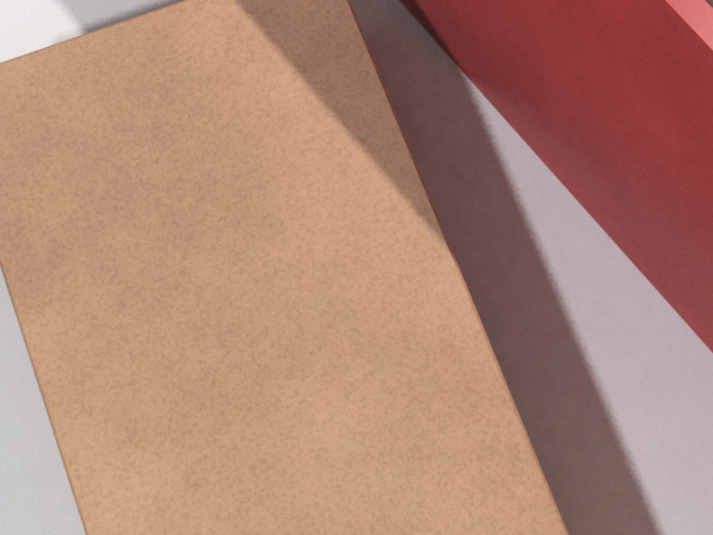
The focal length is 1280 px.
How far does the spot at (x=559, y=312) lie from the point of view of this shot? ~35.8 cm.
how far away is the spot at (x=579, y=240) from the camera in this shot ~36.3 cm.
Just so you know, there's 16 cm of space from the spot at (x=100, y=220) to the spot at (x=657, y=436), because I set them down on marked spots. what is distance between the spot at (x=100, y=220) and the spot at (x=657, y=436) 16 cm.
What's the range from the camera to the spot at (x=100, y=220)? ~31.7 cm.
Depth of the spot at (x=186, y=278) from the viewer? ~31.3 cm.
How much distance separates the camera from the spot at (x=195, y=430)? ~30.4 cm.
